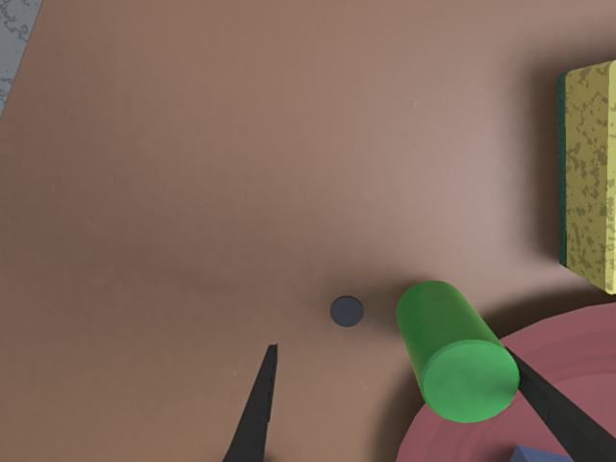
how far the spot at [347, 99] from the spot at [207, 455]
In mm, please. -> about 240mm
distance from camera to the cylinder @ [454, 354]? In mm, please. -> about 149mm
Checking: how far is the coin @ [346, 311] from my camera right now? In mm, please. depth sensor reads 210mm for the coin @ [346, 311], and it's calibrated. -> 210mm
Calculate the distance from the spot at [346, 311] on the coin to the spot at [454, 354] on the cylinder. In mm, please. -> about 73mm
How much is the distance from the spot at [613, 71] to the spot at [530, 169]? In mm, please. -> about 55mm
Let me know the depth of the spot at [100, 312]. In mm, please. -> about 222mm
